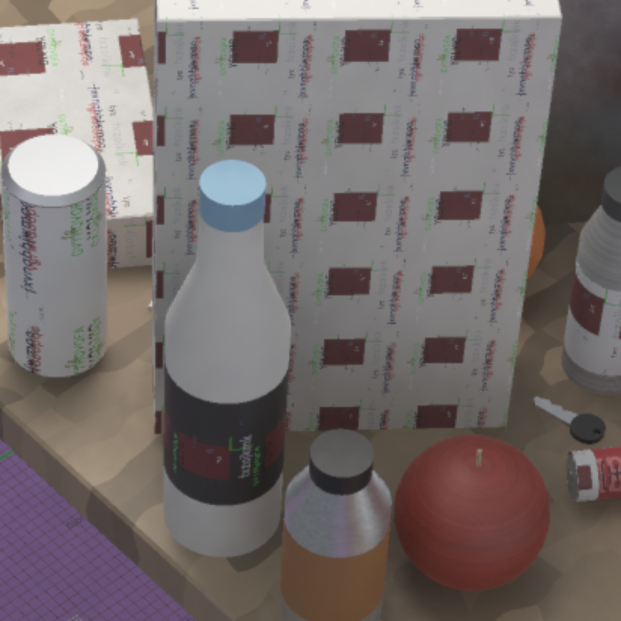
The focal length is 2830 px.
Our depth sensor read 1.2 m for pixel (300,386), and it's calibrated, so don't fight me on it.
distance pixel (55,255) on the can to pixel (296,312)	0.1 m.
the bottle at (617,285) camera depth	1.2 m.
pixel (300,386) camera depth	1.2 m.
